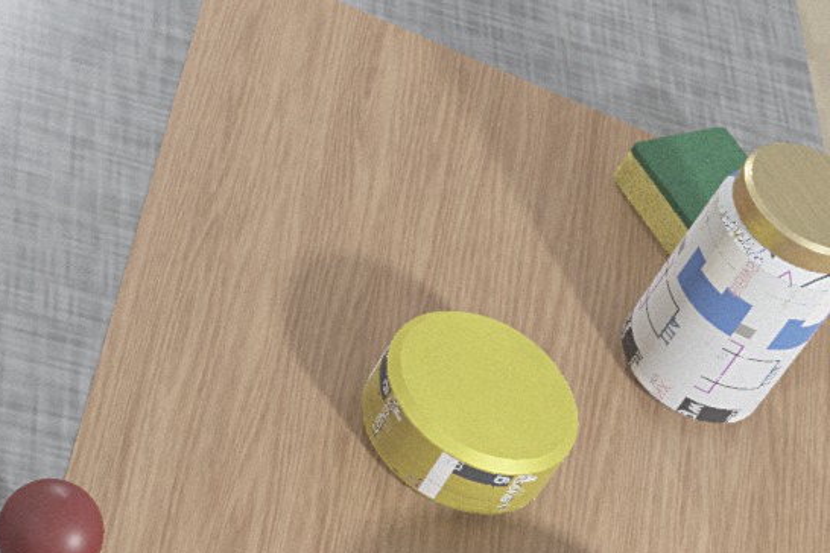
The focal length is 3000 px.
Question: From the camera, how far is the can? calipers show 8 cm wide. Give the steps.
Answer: Real size ≈ 8.0 cm, as given
Endpoints: (383, 355), (555, 470)
Size in the image = sqrt((555 - 383)^2 + (470 - 355)^2) = 207 px
Depth = focal length * real size / size in the image = 3000 * 8.0 / 207 = 115.9 cm
